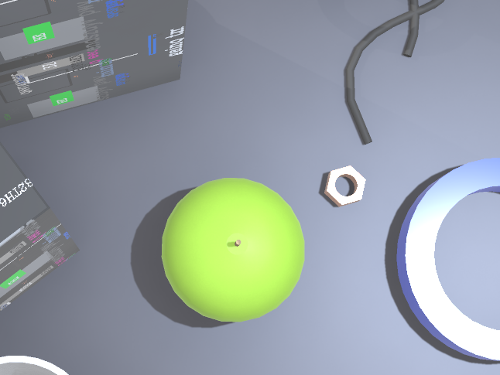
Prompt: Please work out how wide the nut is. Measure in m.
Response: 0.022 m

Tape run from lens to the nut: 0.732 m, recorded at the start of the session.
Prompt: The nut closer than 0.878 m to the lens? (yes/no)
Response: Yes

